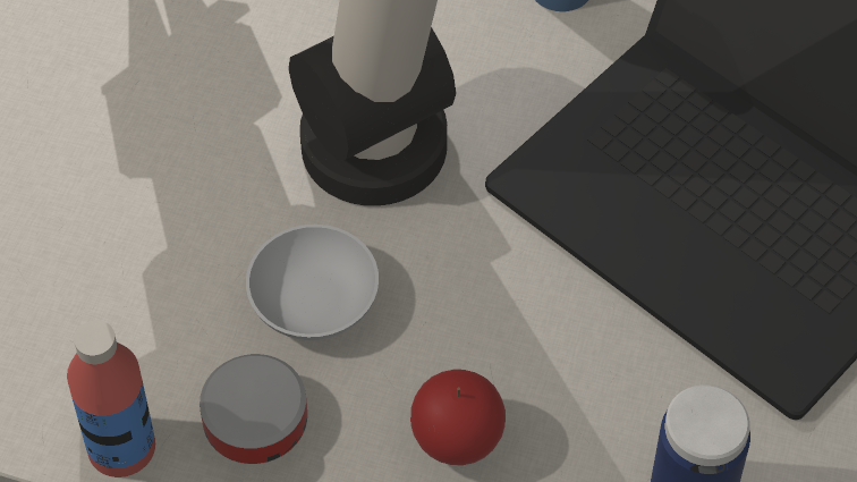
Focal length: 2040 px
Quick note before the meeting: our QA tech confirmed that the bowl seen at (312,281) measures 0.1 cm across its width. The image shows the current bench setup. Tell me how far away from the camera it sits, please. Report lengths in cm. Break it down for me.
0.1 cm can't be right, so I'll go by the picture.
Physical size ≈ 11.0 cm
Edge pixels: (246, 282), (378, 282)
Size in pixels = 378 − 246 = 132 px
Distance from the camera = focal length × physical size / size in pixels = 2040 × 11.0 / 132 = 170.0 cm
